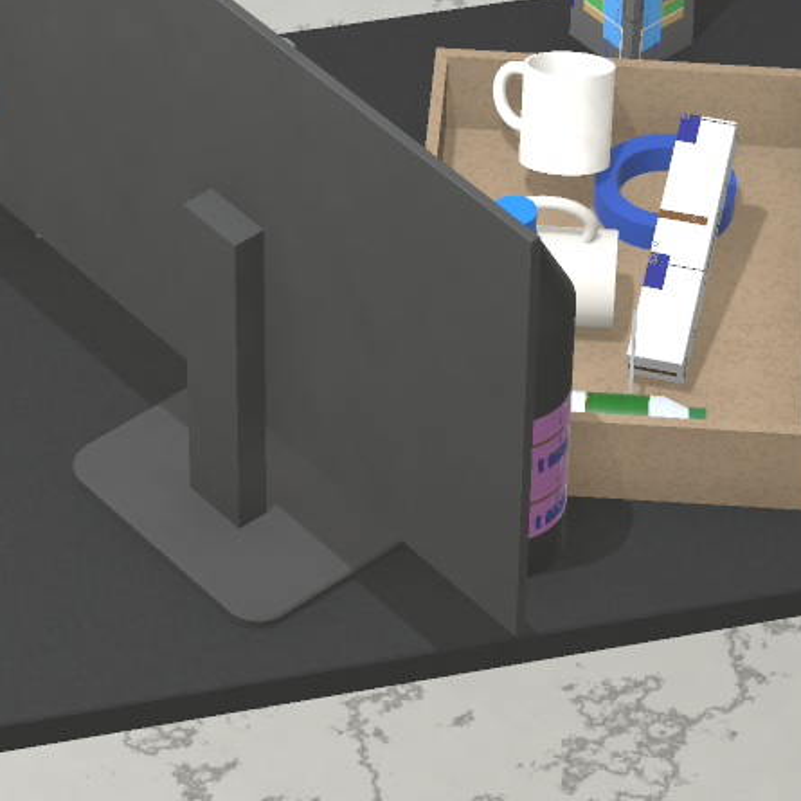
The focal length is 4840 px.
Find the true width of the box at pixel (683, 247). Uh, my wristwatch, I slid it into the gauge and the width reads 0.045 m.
roughly 0.04 m
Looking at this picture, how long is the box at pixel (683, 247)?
I make the box at pixel (683, 247) about 0.2 m.
